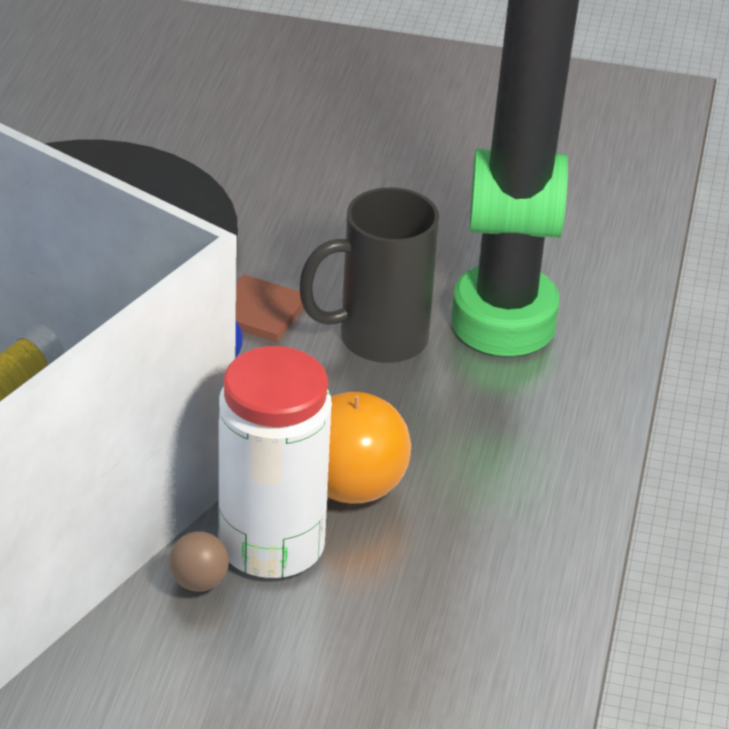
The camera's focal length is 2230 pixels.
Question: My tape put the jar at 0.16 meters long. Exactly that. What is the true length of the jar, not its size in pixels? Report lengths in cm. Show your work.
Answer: True span = 16.0 cm (your figure)
No estimate is needed, so the answer is 16.0 cm.
